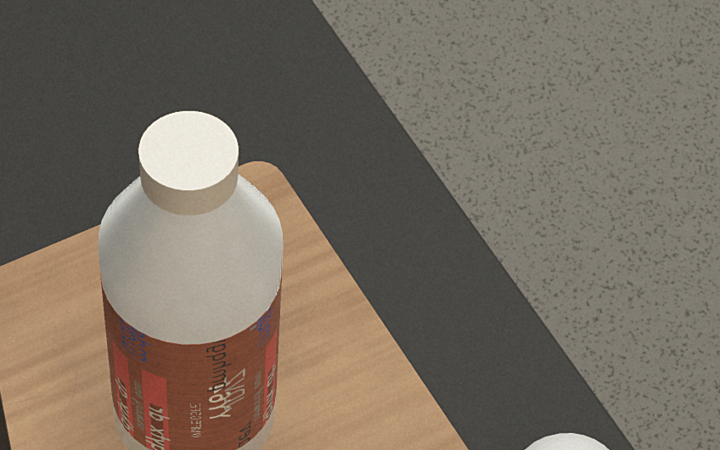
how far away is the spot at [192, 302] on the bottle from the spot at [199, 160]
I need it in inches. 1.9 inches
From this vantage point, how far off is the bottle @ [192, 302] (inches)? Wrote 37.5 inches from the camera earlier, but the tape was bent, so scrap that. 23.3 inches
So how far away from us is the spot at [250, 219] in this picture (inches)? 23.4 inches
